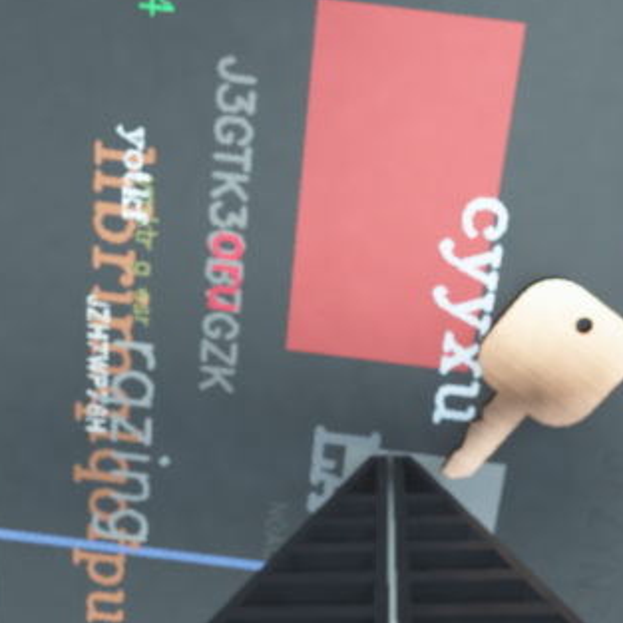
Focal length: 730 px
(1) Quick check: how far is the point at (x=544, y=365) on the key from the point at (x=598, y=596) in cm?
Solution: 5.9 centimeters
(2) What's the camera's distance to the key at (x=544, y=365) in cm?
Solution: 14.3 centimeters
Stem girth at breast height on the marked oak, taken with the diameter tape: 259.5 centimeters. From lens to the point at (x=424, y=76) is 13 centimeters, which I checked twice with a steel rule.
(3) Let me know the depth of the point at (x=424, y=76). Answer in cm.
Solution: 13 centimeters
